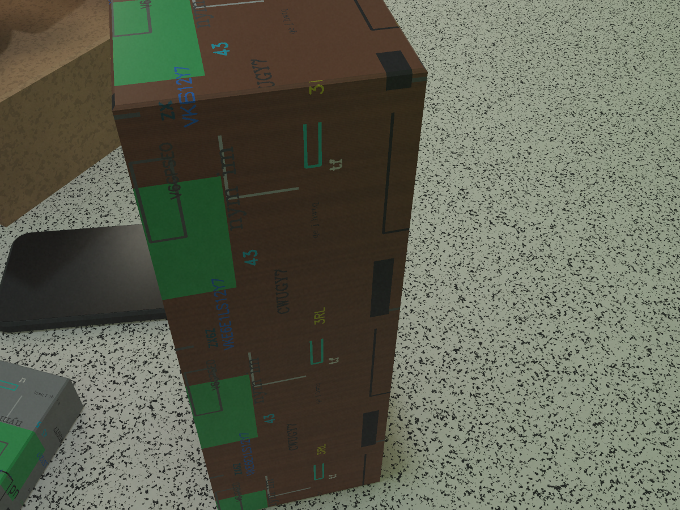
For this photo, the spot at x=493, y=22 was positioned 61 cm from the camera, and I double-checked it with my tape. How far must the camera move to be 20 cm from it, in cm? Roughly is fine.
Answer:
41 cm
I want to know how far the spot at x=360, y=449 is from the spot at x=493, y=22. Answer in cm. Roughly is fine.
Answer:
about 45 cm
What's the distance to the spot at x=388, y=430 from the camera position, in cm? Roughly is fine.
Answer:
about 33 cm
